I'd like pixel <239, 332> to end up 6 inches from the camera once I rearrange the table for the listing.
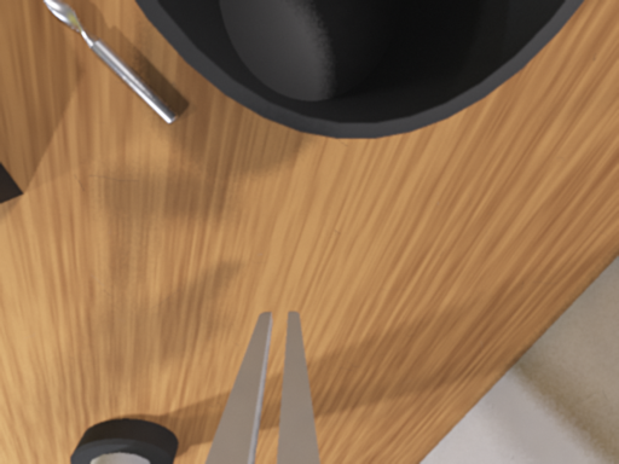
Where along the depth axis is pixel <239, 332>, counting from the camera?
9 inches
